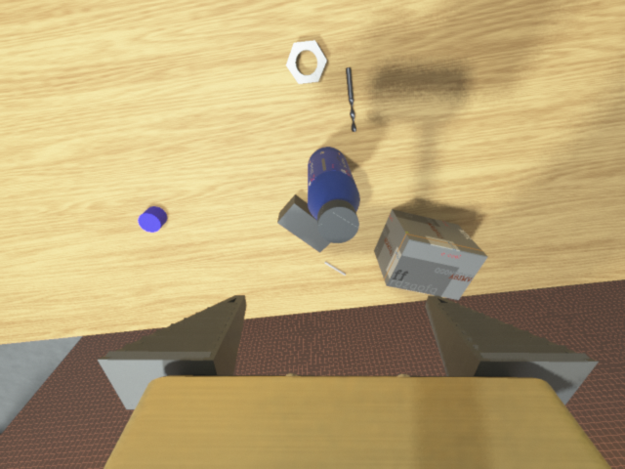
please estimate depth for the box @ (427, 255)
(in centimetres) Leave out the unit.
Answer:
30.4
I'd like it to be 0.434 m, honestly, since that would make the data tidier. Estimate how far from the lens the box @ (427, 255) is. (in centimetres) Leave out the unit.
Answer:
30.4
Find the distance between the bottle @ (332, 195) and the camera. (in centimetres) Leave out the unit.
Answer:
21.8
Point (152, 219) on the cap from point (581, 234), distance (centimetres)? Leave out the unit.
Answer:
54.5
